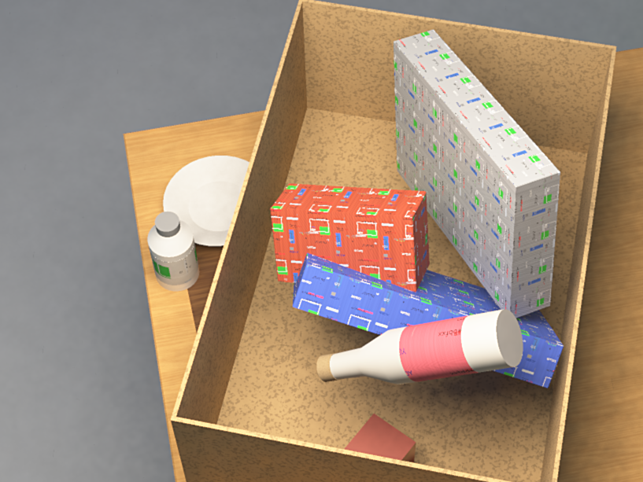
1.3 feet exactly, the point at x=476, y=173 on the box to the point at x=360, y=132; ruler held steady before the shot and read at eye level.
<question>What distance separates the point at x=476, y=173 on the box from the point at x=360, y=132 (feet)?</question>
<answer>1.3 feet</answer>
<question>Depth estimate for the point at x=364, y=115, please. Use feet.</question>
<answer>Approx. 6 feet</answer>
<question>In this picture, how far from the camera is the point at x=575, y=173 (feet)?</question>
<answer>Approx. 5.8 feet</answer>
